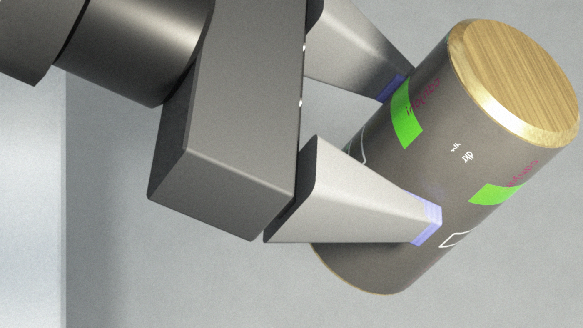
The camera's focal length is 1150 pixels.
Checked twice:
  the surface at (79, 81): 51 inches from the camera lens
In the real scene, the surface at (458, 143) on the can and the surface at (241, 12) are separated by 3 inches, point to point.
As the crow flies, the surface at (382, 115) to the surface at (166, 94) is 3 inches.
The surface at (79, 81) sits 51 inches from the camera.
